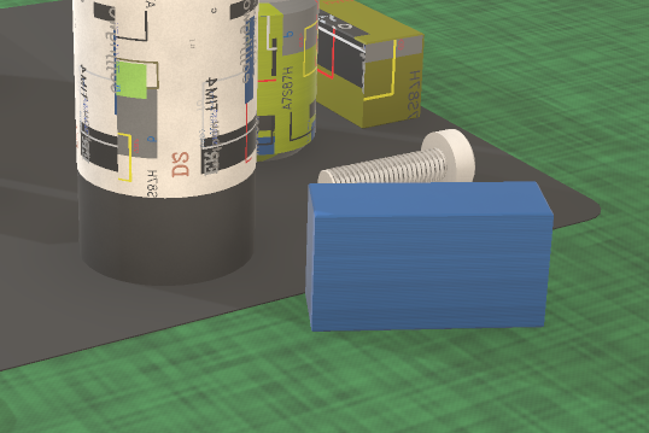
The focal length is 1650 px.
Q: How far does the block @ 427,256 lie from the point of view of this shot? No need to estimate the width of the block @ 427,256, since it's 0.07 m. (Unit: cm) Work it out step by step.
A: Actual size = 7.0 cm (from the question)
Edges: (428, 182), (430, 328)
Apparent size = √((430 − 428)² + (328 − 182)²) = 146 px
Distance = focal length × actual size ÷ apparent size = 1650 × 7.0 ÷ 146 = 79.1 cm
